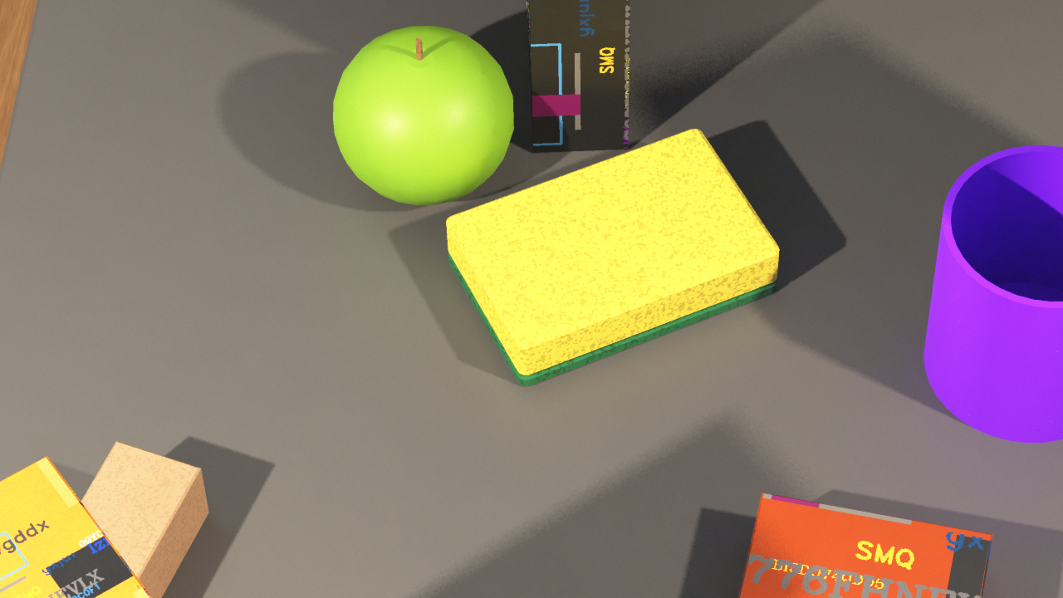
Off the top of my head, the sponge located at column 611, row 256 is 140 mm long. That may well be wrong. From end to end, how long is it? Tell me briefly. 113 mm or so.
